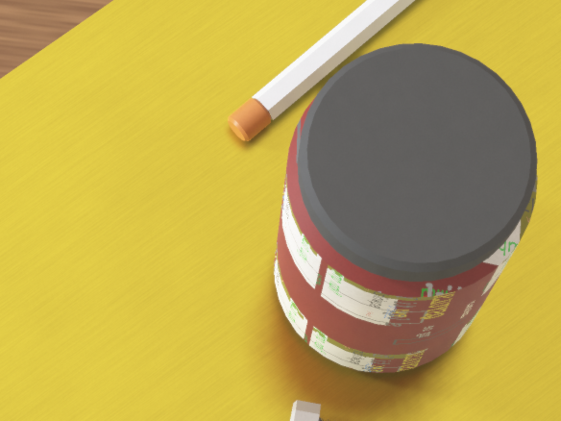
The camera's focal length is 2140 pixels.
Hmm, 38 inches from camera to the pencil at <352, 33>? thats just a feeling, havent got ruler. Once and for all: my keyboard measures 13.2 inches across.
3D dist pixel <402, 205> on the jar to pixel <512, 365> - 5.7 inches
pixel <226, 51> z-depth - 28 inches
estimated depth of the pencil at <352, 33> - 27.7 inches
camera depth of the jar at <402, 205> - 21.9 inches
